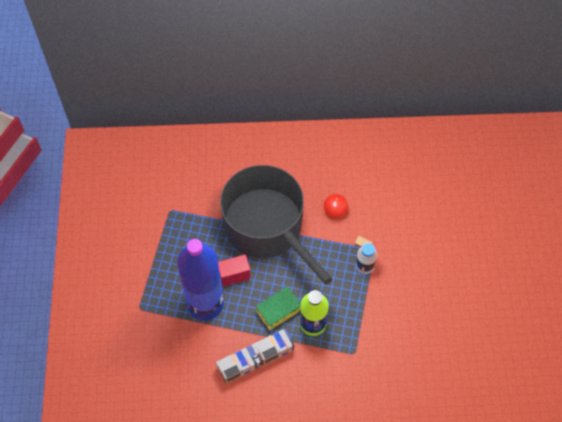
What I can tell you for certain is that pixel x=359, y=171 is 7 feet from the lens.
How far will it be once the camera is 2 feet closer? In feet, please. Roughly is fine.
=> 5
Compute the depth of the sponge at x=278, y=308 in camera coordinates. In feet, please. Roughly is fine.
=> 6
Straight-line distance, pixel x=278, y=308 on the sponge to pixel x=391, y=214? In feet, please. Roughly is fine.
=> 1
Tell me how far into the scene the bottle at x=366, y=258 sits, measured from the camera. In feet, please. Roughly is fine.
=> 6
